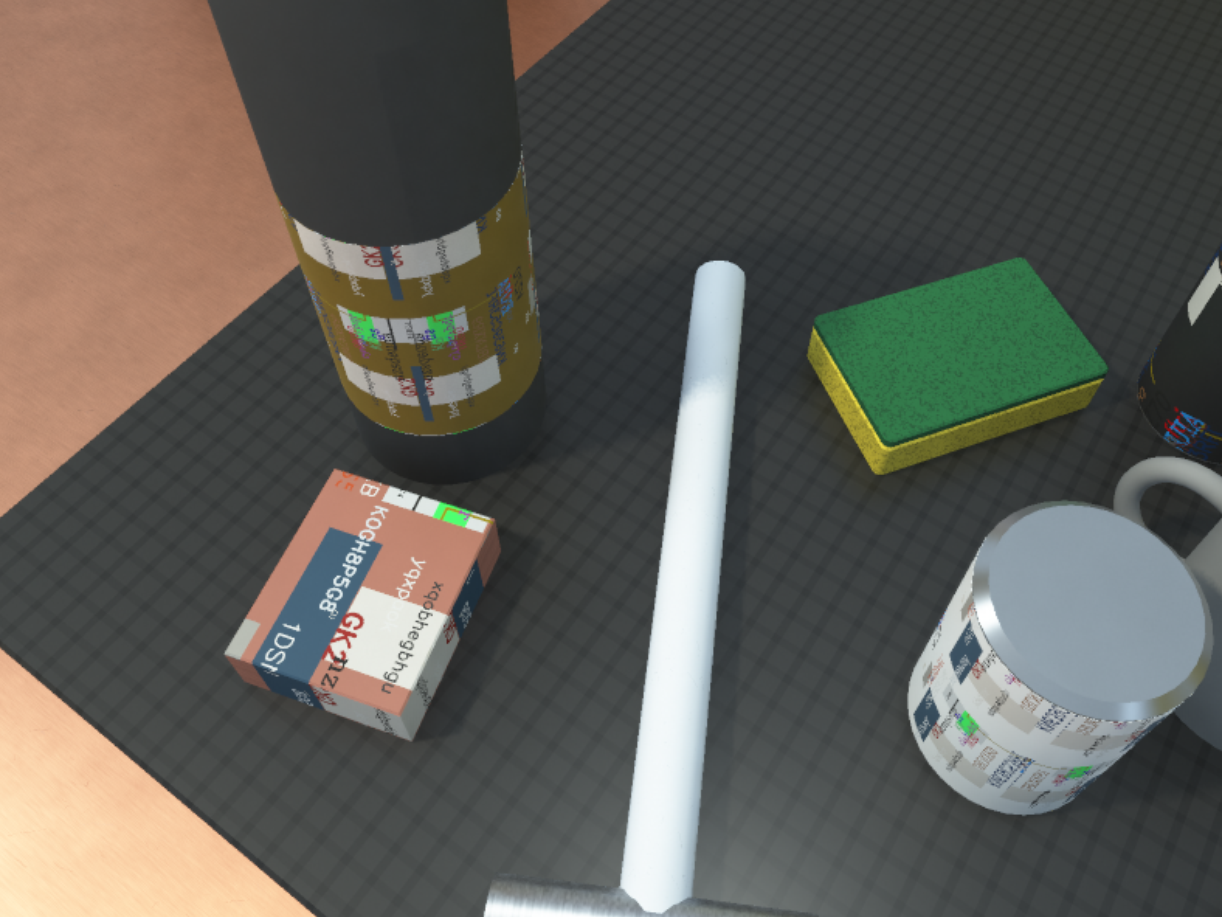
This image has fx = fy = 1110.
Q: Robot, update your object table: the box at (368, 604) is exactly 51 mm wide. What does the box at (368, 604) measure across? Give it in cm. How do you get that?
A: Physical size = 5.1 cm (from the question)
No estimate is needed, so the answer is 5.1 cm.
